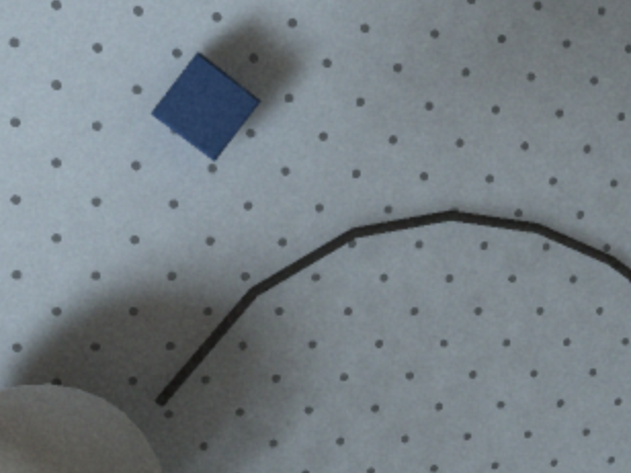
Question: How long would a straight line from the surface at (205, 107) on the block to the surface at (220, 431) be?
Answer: 10 cm

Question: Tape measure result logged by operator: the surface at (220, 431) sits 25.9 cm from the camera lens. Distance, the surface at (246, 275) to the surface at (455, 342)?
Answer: 7 cm

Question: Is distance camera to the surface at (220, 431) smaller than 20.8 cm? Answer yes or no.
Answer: No

